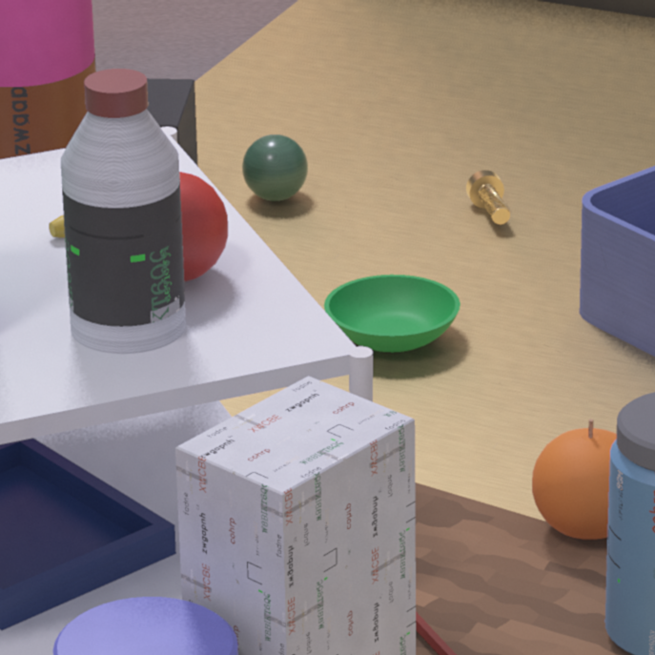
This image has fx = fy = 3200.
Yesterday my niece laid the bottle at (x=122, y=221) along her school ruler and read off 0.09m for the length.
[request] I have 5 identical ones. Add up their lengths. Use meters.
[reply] 0.45m
